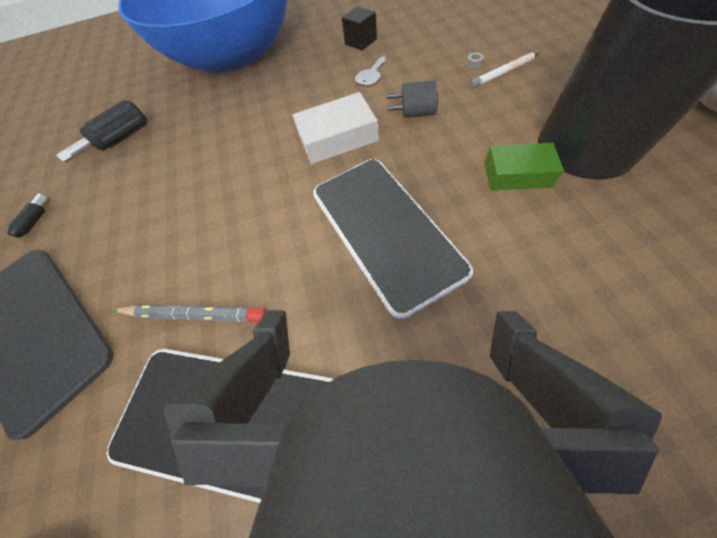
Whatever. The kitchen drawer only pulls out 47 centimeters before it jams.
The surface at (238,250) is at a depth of 24.7 centimeters.
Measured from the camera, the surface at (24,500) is 17.9 centimeters away.
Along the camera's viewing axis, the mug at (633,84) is 18 centimeters out.
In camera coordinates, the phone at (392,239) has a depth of 22.7 centimeters.
